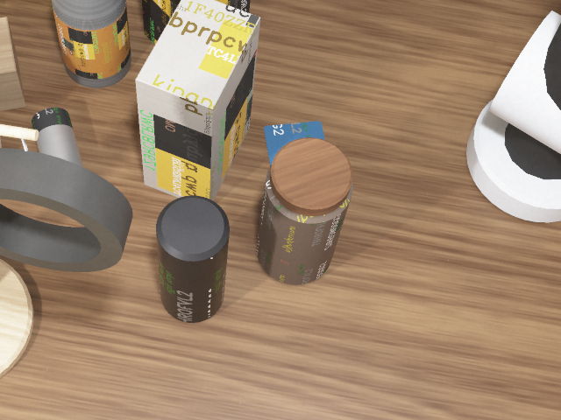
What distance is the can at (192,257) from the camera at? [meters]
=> 0.709 meters.
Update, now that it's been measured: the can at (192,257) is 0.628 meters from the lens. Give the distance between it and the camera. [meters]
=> 0.628 meters.
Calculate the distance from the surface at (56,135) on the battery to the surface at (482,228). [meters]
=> 0.338 meters.
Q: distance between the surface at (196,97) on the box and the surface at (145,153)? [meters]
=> 0.103 meters.
